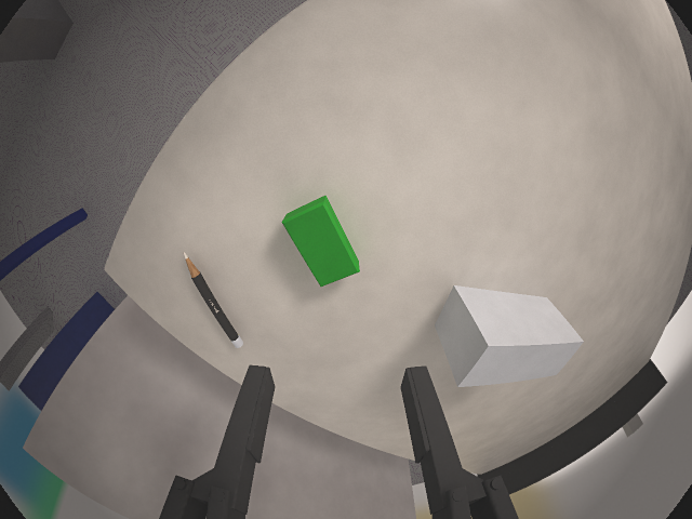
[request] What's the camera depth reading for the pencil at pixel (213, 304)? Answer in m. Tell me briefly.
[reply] I'd estimate 0.163 m.
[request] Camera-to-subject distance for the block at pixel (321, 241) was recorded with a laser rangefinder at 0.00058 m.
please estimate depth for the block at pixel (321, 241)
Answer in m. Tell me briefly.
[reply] Roughly 0.131 m. The 0.00058 m figure must have the wrong number or unit.
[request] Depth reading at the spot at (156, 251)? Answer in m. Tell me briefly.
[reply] That's 0.149 m.
